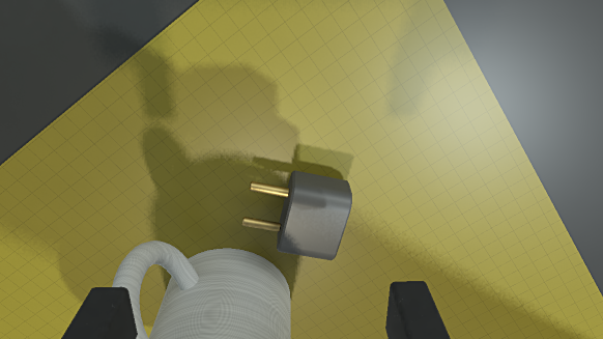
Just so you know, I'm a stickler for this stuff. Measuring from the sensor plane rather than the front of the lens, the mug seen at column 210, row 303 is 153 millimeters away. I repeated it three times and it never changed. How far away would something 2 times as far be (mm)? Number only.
306
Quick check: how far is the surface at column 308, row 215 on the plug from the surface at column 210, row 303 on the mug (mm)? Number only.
46
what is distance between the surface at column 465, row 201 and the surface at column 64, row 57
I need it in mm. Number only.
157
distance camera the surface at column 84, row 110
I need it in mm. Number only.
154
